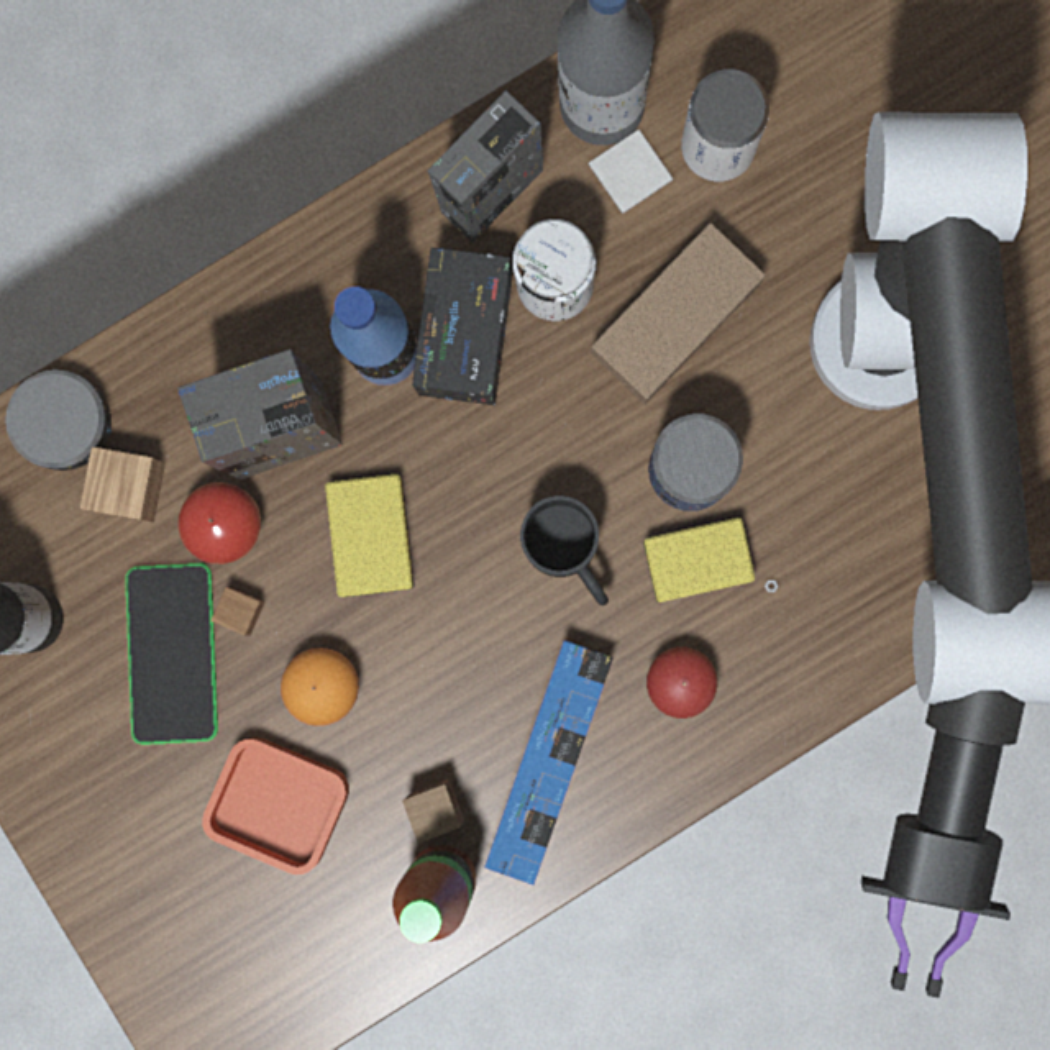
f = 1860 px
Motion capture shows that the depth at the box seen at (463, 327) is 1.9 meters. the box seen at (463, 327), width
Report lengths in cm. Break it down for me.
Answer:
Distance from the camera: about 190.0 cm (from the question)
Edges: (420, 320), (505, 332)
Size in pixels = sqrt((505 - 420)^2 + (332 - 320)^2) = 86 px
Real size = distance from the camera * size in pixels / focal length = 190.0 * 86 / 1860 = 8.8 cm
